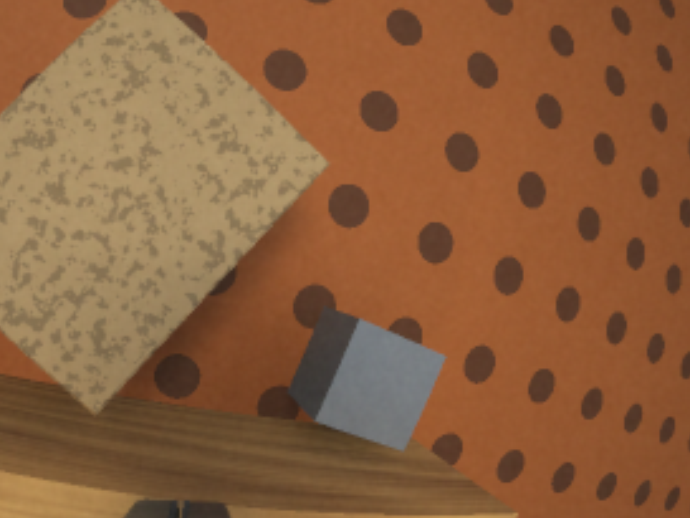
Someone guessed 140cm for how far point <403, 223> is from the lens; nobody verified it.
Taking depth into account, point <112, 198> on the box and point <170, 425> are 7cm apart.
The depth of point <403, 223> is 18cm.
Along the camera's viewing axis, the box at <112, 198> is 11cm out.
